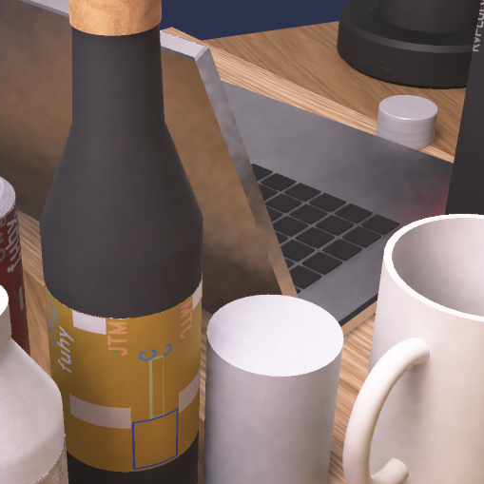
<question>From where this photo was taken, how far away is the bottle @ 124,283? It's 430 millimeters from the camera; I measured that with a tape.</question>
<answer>430 millimeters.</answer>
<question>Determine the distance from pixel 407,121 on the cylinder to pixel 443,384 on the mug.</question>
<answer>Around 416 millimeters.</answer>
